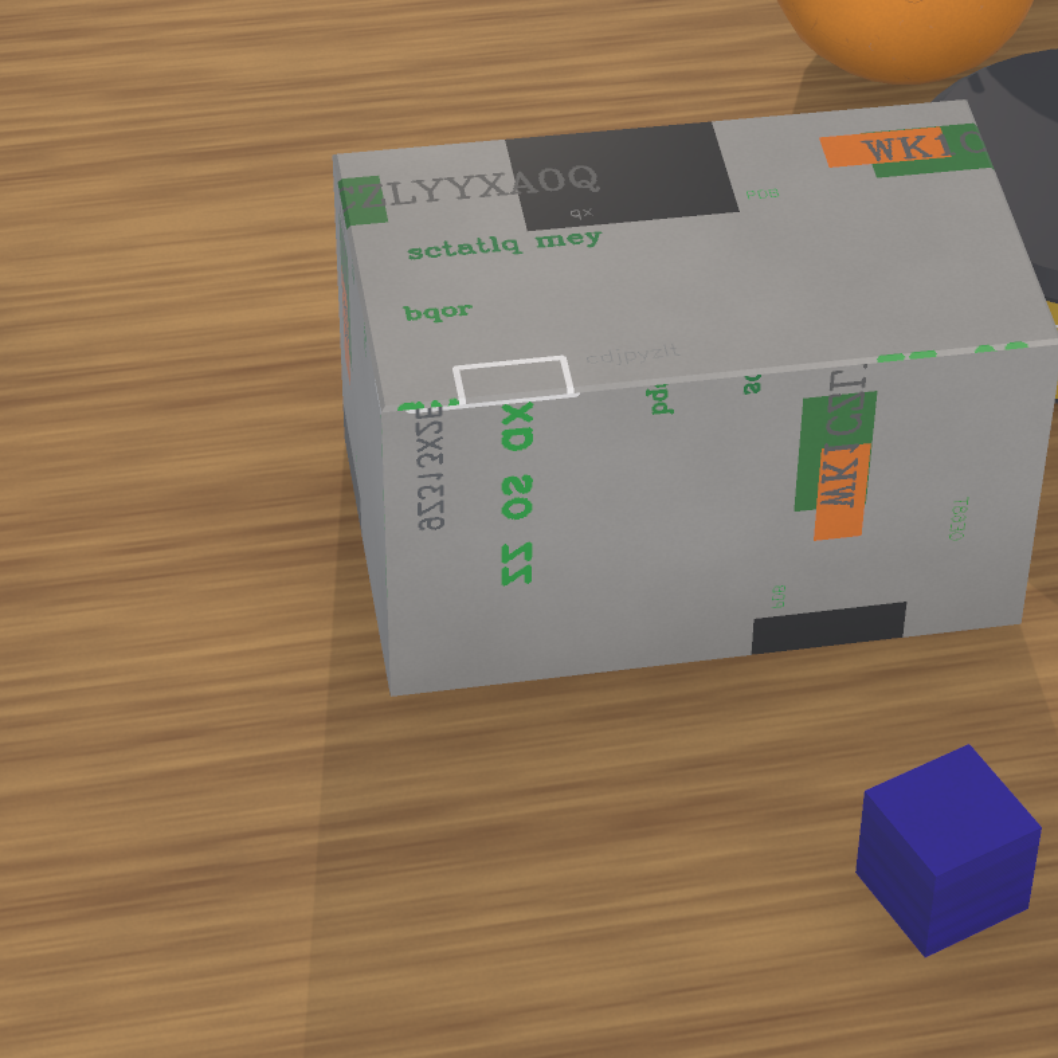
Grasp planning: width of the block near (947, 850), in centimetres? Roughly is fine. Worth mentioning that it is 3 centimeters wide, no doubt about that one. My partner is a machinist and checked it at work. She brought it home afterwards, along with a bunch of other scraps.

3 centimeters

